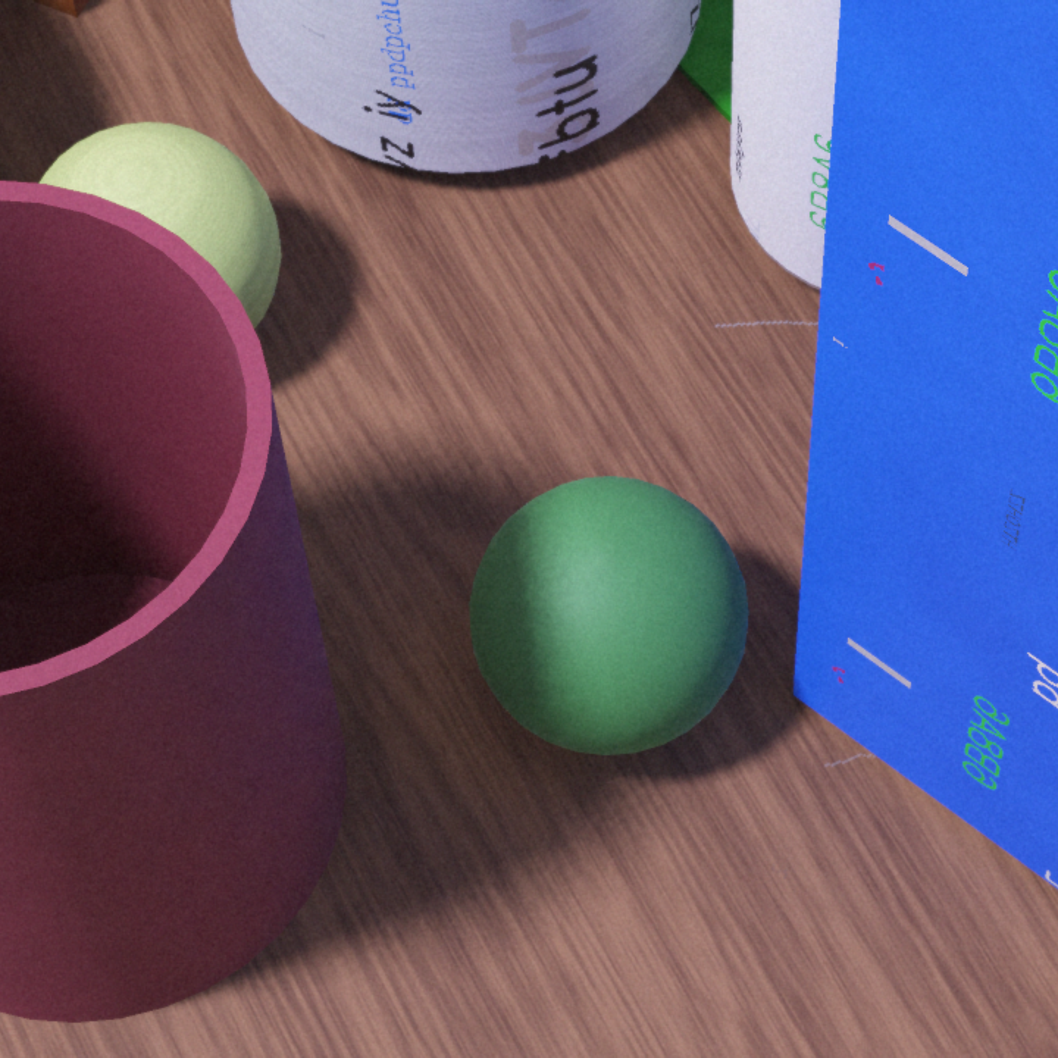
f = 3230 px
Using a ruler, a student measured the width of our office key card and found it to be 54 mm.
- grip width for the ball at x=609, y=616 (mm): 40
